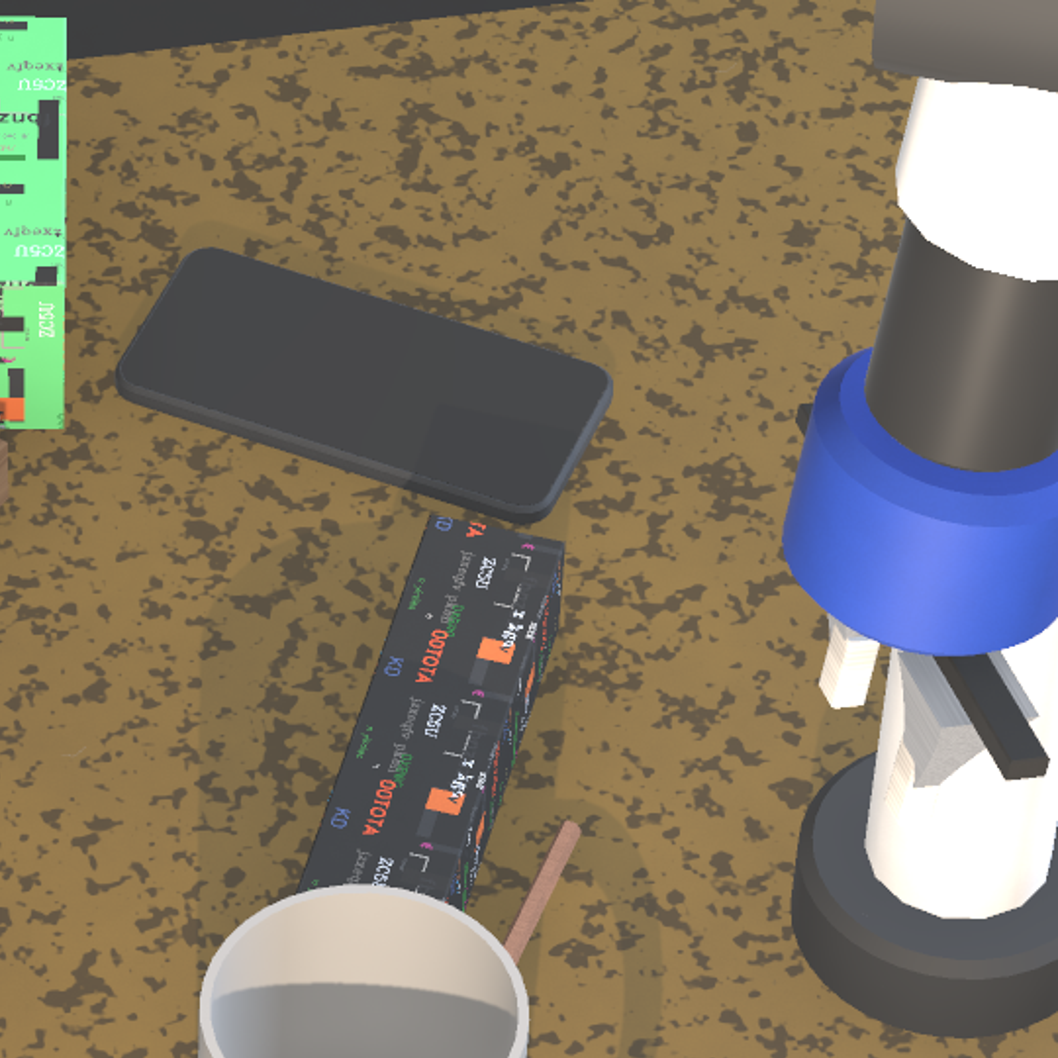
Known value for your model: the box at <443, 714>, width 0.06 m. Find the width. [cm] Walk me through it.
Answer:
True span = 6.0 cm (from the question)
So the width is 6.0 cm.
